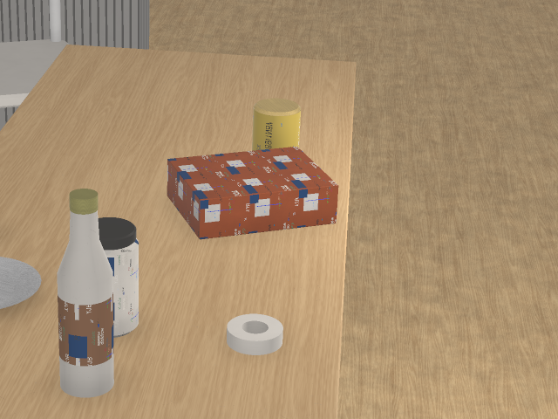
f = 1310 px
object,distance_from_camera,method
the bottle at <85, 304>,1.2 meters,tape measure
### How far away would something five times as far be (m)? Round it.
6 meters

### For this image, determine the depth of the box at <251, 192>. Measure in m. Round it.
about 1.6 meters

